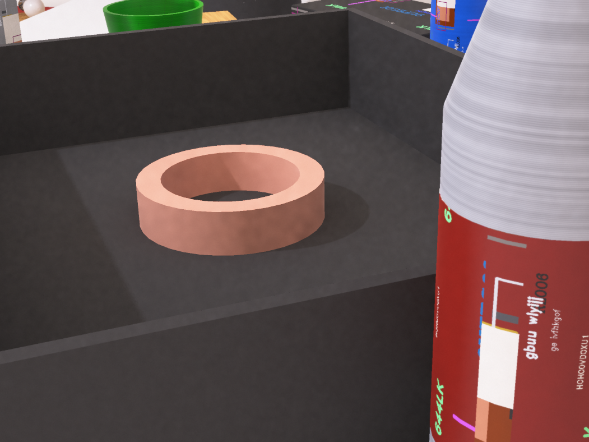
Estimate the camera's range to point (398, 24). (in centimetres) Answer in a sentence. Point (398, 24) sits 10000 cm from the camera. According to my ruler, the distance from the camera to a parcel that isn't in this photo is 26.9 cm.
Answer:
I think there's been a mix-up: it looks like 81.3 cm, not 10000 cm.
